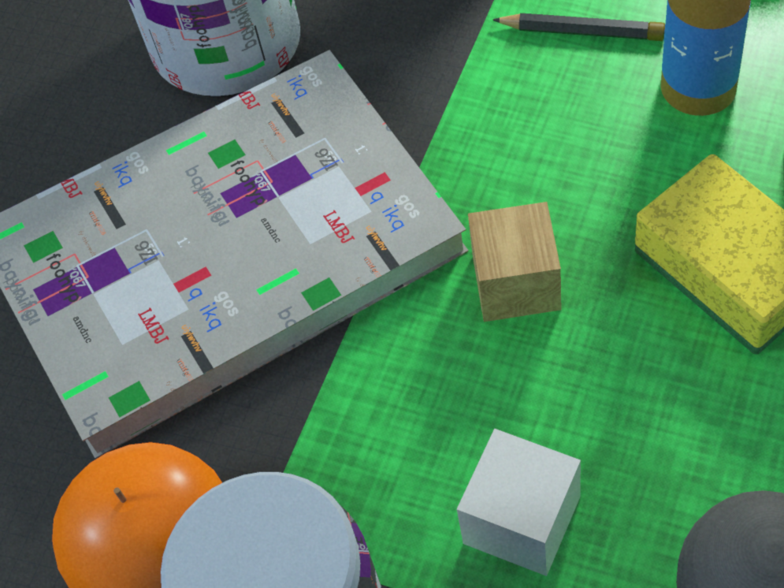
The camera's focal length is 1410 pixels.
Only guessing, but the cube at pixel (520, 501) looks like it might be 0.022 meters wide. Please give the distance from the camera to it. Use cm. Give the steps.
True size ≈ 4.9 cm
Edges: (470, 481), (569, 520)
Size in the image = √((569 − 470)² + (520 − 481)²) = 106 px
Distance = focal length × true size ÷ size in the image = 1410 × 4.9 ÷ 106 = 65.2 cm
